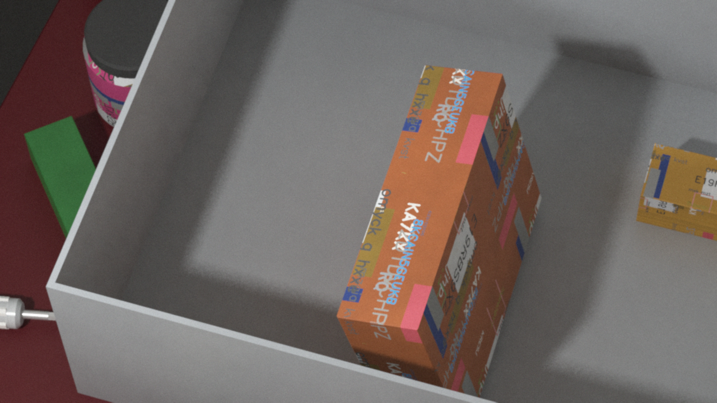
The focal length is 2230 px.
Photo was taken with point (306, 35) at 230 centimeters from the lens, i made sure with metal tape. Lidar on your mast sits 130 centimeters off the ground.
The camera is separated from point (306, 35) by 230 centimeters.
